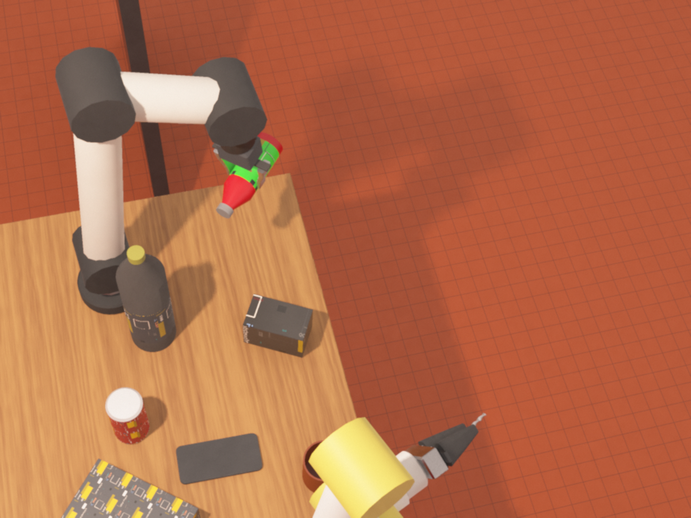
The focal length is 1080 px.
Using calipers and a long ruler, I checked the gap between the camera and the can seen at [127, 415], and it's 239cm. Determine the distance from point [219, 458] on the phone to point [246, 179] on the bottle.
65cm

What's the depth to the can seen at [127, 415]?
239cm

